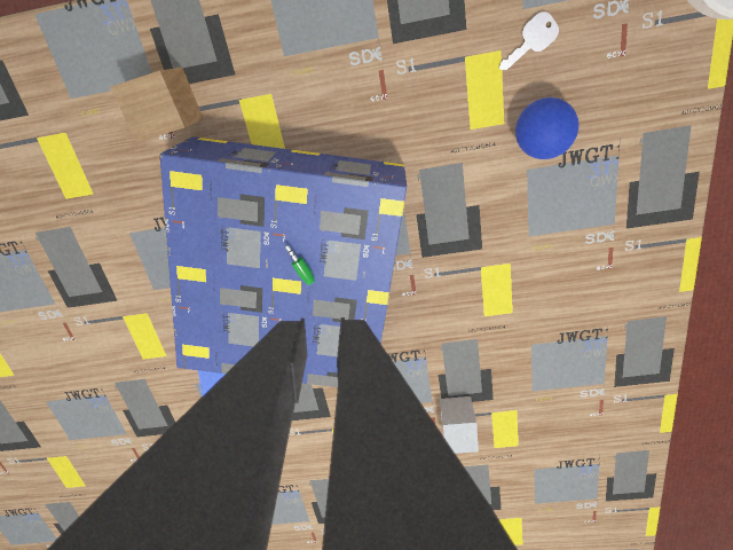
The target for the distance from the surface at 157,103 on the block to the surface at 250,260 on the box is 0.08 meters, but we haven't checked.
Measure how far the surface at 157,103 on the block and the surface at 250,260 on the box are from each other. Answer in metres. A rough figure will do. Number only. 0.13
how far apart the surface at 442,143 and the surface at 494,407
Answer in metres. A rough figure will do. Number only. 0.28
